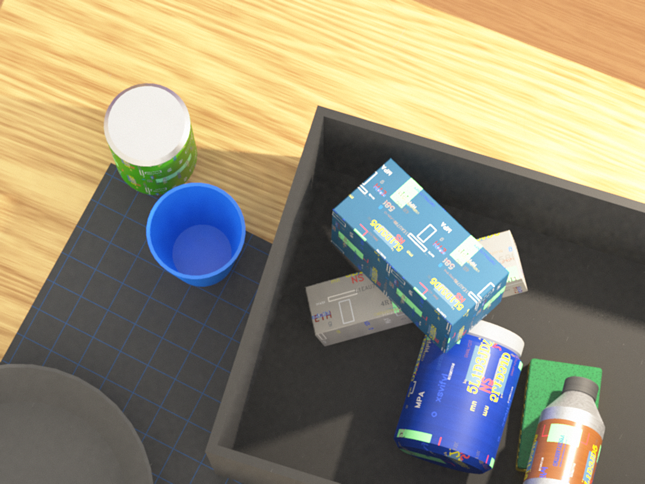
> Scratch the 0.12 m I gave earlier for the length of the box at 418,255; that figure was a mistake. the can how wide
0.07 m
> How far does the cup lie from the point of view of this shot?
1.81 m
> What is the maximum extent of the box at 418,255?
0.15 m
